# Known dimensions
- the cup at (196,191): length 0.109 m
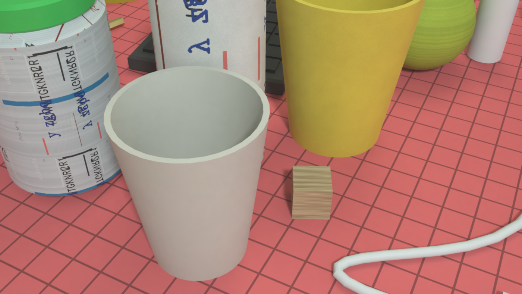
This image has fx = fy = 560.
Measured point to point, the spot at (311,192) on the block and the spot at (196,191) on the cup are 0.095 m apart.
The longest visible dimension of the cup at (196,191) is 0.109 m.
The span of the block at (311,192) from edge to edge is 0.023 m.
